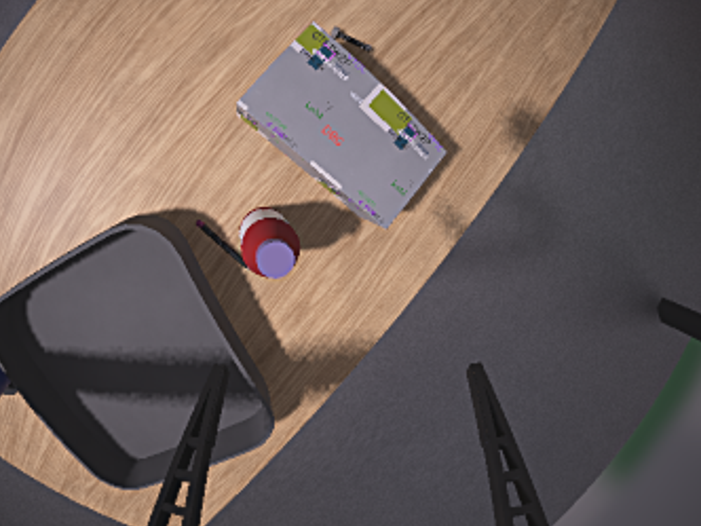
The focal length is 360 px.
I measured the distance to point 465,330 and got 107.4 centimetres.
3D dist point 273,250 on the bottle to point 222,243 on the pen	9.2 centimetres
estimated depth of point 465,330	107.4 centimetres
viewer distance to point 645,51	105.7 centimetres
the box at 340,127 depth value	22.7 centimetres
